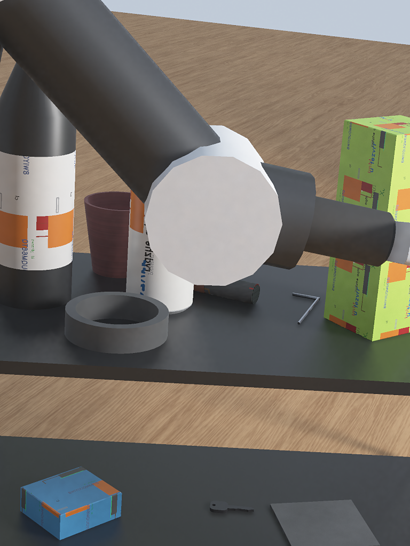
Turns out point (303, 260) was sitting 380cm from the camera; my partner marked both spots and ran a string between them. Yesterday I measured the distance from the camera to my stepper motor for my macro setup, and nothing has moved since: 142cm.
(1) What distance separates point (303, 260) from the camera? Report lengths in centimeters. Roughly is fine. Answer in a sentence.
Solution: That's 380cm.
